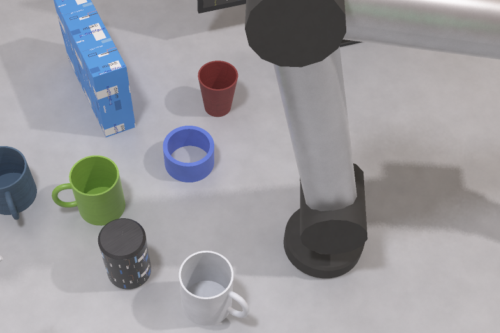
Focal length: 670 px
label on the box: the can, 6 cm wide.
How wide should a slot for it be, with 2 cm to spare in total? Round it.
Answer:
8 cm
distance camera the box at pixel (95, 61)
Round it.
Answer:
about 99 cm
